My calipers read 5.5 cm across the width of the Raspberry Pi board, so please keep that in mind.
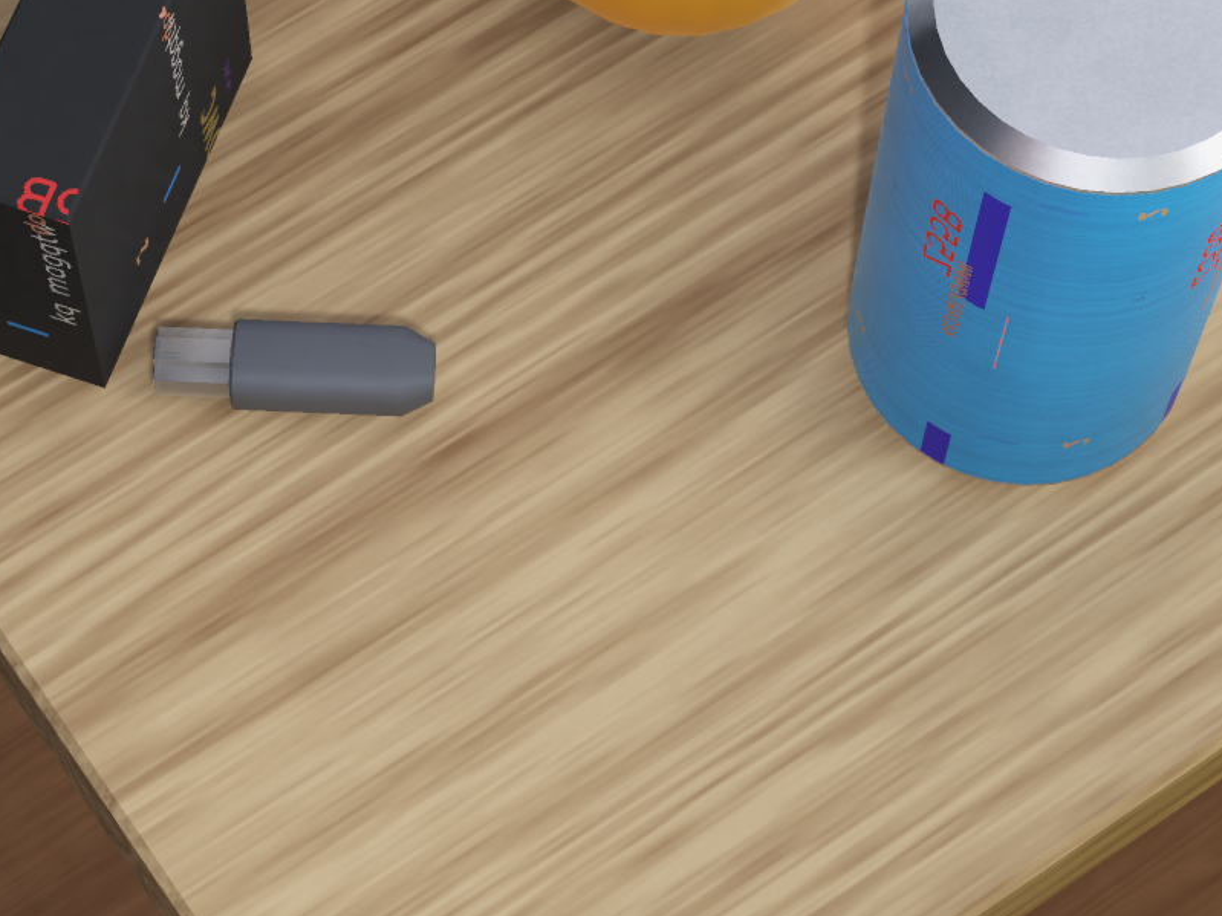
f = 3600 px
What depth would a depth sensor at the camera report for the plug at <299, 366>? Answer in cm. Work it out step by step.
True span ≈ 1.7 cm
Edges: (292, 410), (296, 321)
Span in the image = √((296 - 292)² + (410 - 321)²) = 89 px
Distance = focal length × true span / span in the image = 3600 × 1.7 / 89 = 68.8 cm
